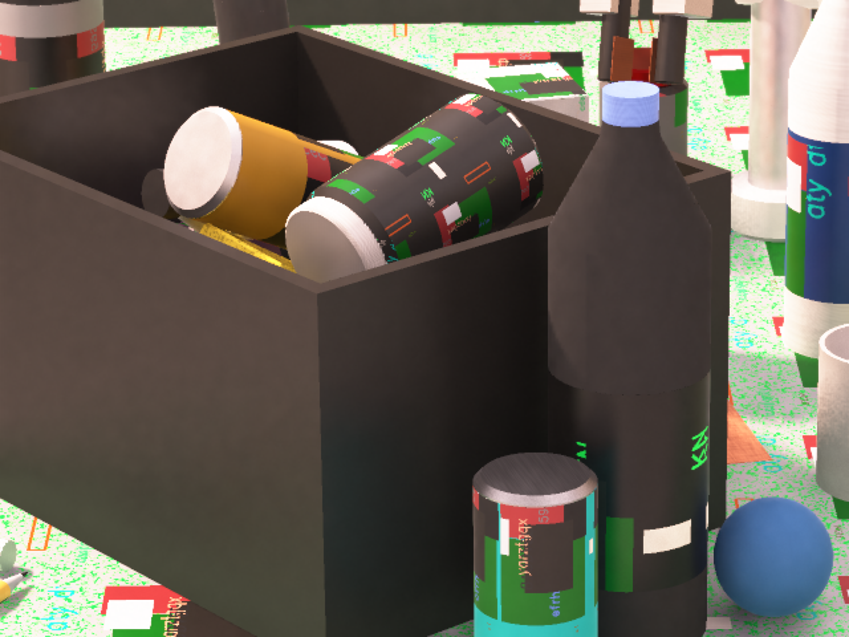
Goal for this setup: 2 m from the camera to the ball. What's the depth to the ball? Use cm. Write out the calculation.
True size ≈ 6.5 cm
Endpoints: (714, 557), (832, 557)
Size in the image = 832 − 714 = 118 px
Focal length ≈ 3730 px
Distance from the camera = focal length × true size / size in the image = 3730 × 6.5 / 118 = 205.5 cm
